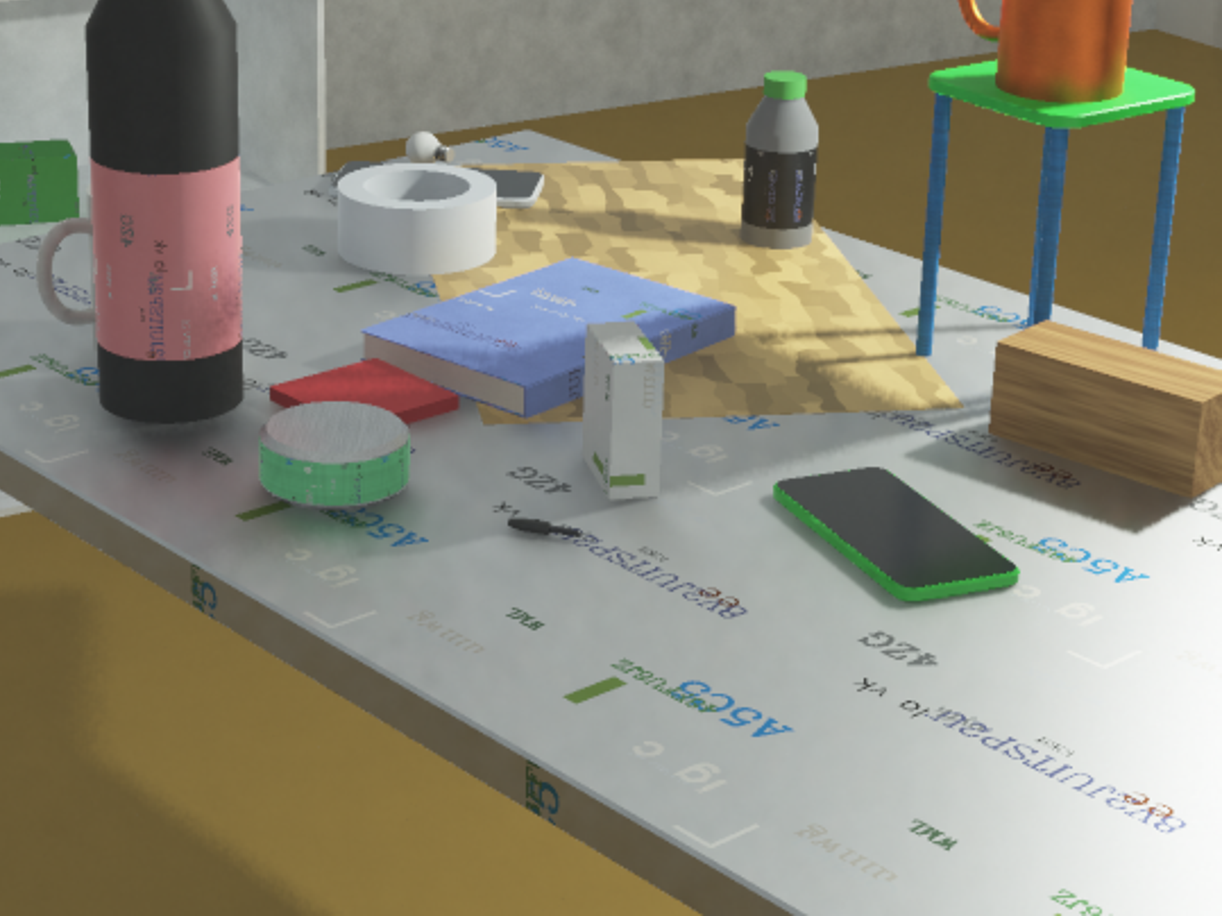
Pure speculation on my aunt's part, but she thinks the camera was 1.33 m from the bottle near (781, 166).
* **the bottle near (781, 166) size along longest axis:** 0.13 m
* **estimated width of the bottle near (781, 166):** 0.05 m
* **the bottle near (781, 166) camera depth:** 1.92 m
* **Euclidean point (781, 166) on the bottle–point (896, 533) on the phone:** 0.52 m
